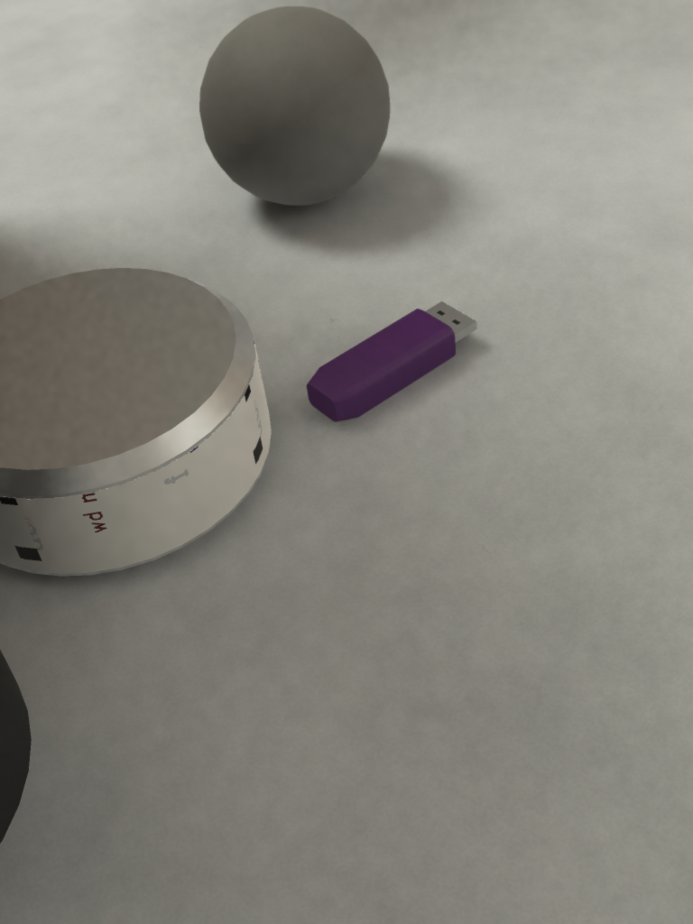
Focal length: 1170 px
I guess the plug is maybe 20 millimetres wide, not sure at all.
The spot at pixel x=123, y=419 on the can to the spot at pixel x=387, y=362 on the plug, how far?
77 millimetres
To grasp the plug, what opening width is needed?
17 millimetres
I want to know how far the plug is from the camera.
311 millimetres
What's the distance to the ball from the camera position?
348 millimetres
